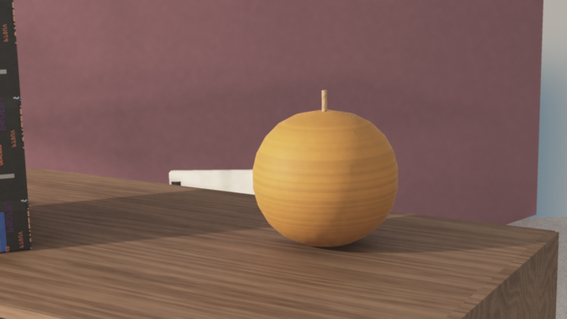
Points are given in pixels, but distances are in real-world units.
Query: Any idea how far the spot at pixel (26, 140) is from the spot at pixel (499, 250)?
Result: roughly 2.96 m
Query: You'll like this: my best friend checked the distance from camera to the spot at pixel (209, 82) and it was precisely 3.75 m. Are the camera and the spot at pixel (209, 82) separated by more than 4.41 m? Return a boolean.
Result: false
